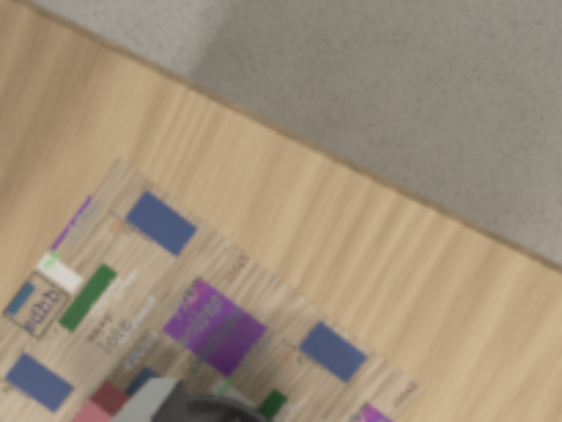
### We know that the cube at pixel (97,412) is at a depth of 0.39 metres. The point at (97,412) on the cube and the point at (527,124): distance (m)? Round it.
0.64

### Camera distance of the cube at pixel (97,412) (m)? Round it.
0.39

